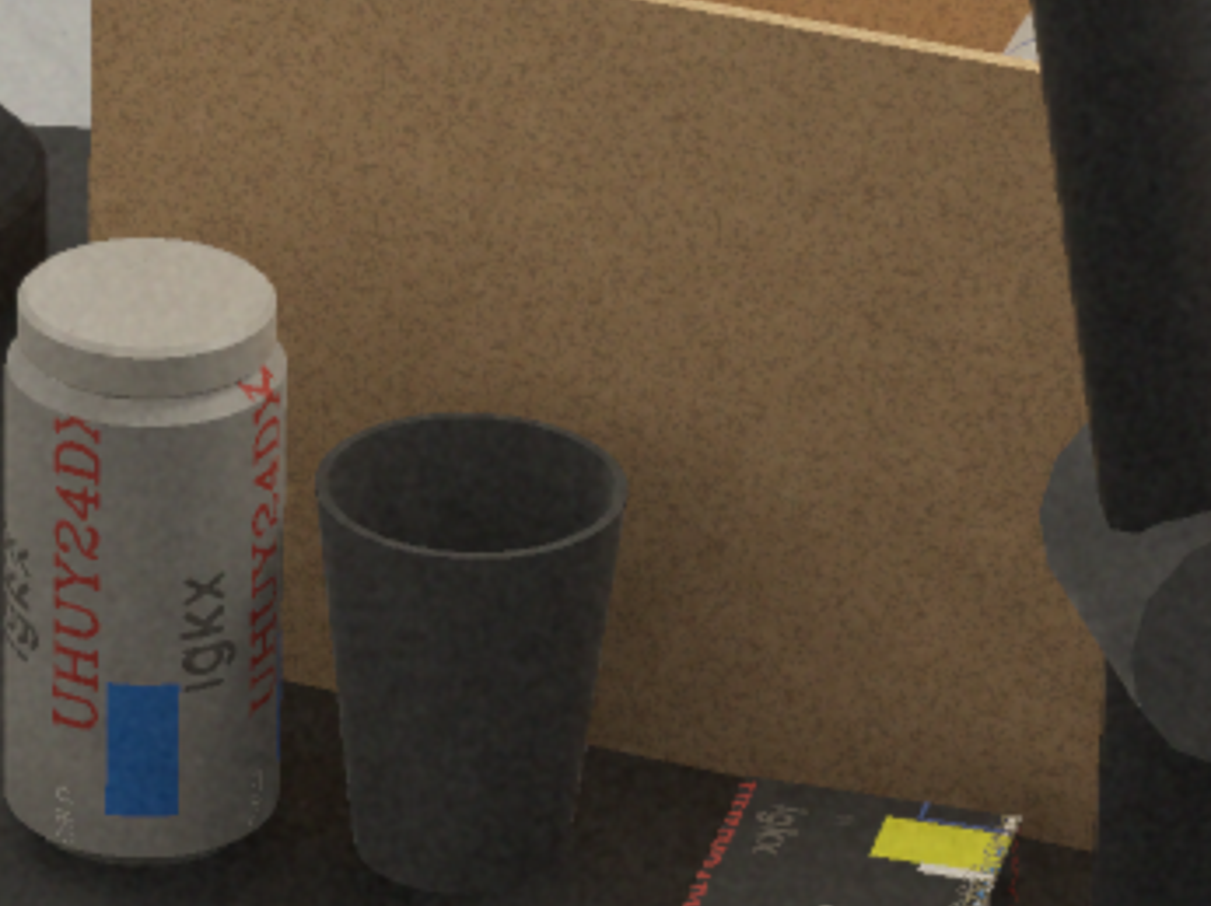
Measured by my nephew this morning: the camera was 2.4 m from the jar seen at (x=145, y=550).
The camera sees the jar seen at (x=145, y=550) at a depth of 2.4 m.
